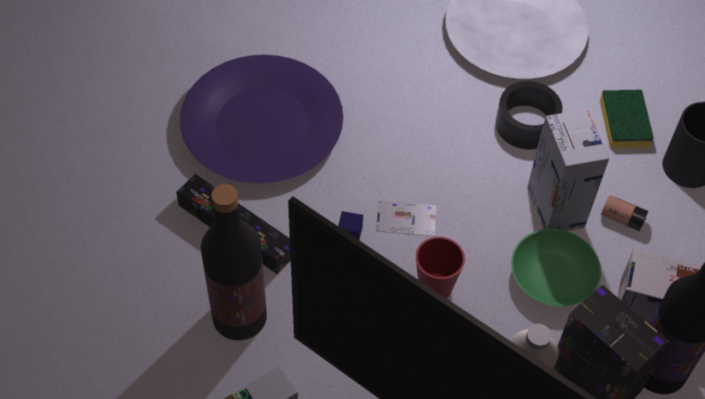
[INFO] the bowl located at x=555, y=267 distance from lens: 1.65 m
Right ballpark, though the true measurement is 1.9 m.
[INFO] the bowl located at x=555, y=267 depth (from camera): 1.9 m
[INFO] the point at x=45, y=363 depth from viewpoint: 1.79 m
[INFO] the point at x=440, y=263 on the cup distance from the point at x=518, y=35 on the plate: 0.55 m
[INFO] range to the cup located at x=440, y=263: 1.87 m
